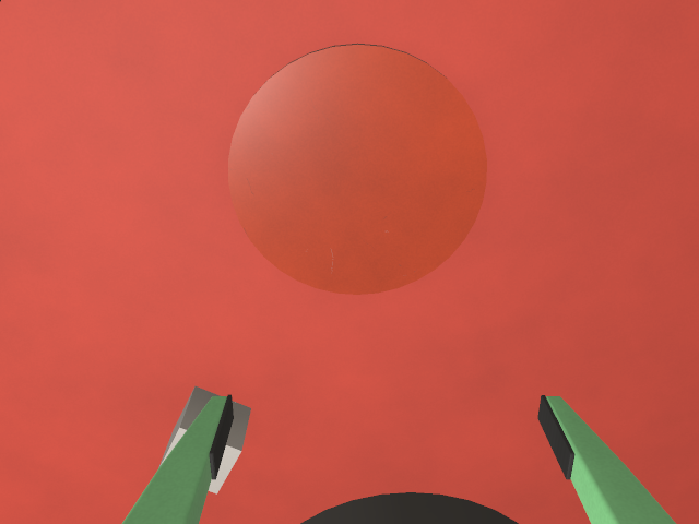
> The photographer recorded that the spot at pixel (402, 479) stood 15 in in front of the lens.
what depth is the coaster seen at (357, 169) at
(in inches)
The depth is 11.3 in.
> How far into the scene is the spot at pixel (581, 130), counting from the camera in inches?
The depth is 11.2 in.
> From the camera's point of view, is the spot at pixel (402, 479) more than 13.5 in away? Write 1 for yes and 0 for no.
1
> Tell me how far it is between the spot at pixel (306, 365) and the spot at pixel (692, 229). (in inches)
8.6 in
